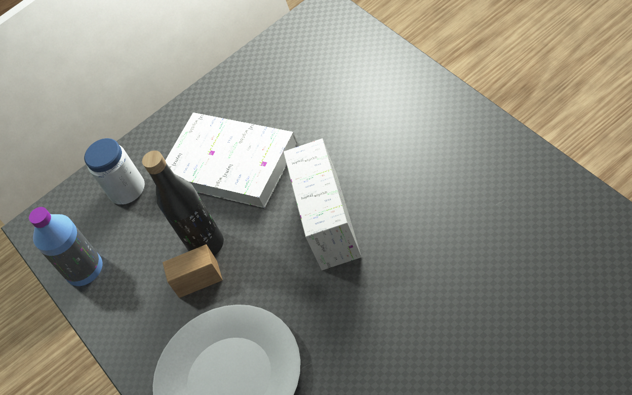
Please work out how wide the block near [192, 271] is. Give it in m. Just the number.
0.08
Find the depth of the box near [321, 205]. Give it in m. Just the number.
1.48
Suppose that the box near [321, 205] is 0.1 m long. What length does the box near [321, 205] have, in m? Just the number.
0.1
